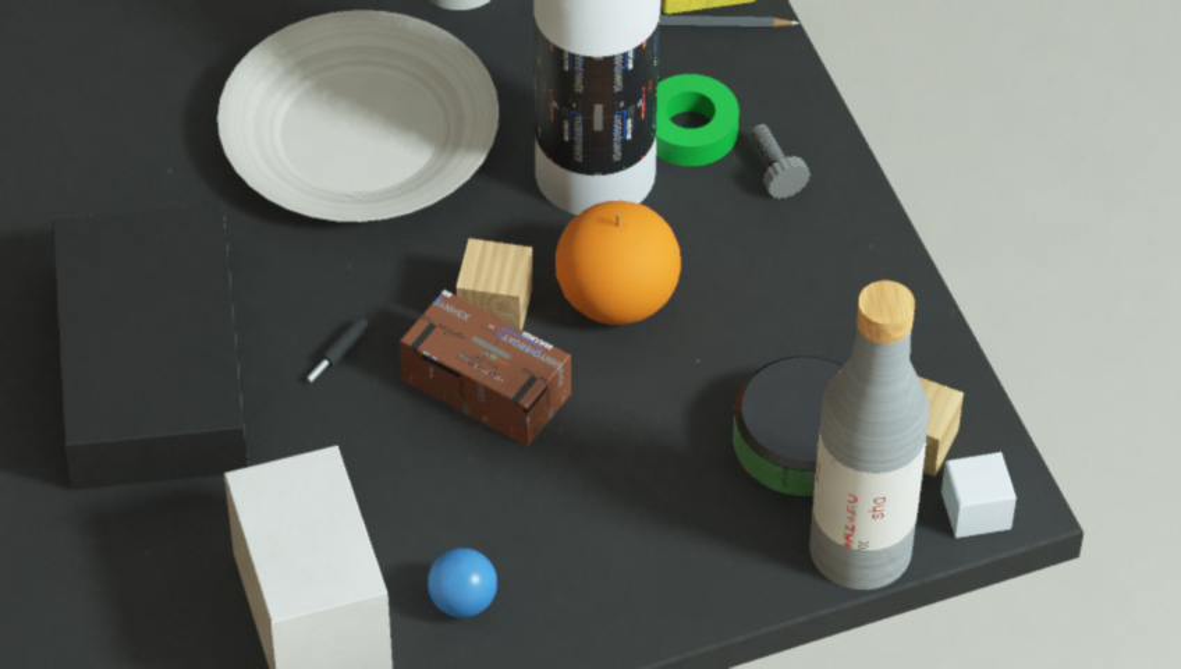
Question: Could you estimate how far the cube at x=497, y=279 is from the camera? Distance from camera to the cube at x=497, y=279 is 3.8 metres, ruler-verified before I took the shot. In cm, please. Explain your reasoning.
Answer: Depth ≈ 380.0 cm, as given
There's nothing to calculate: the depth is 380.0 cm.
